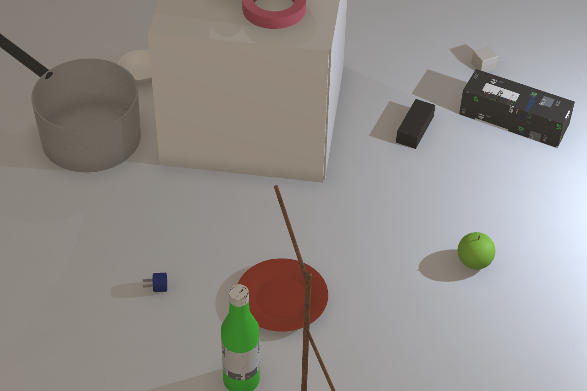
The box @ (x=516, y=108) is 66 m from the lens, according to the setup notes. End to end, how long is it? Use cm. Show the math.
66 m can't be right, so I'll go by the picture.
Distance ≈ 241.0 cm
Edge pixels: (462, 90), (569, 125)
Apparent span = √((569 - 462)² + (125 - 90)²) = 113 px
Focal length ≈ 1230 px
Real span = distance · apparent span / focal length = 241.0 · 113 / 1230 = 22.1 cm
